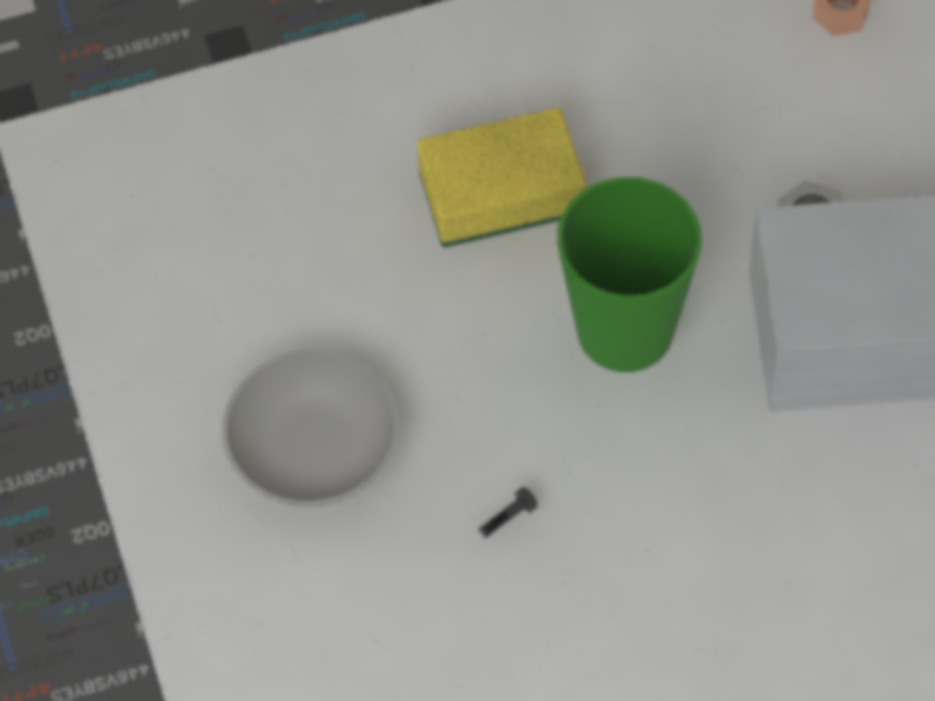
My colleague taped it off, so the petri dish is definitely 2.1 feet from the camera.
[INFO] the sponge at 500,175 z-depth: 5.9 feet.
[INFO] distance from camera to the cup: 5.9 feet.
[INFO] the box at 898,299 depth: 5.7 feet.
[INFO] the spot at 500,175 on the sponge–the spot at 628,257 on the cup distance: 0.3 feet.
